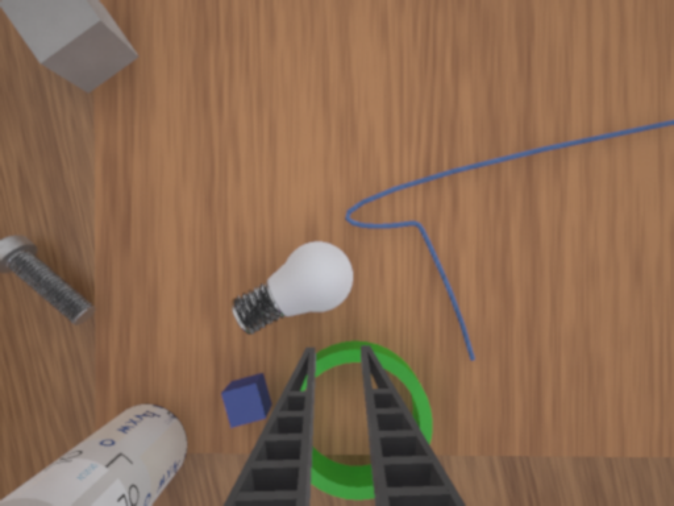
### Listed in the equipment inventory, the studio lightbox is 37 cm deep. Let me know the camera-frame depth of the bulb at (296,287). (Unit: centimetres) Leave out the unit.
22.6

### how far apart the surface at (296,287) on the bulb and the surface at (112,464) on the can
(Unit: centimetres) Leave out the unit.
12.6

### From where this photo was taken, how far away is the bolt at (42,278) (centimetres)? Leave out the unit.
25

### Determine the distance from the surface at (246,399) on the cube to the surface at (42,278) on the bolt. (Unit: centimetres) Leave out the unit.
15

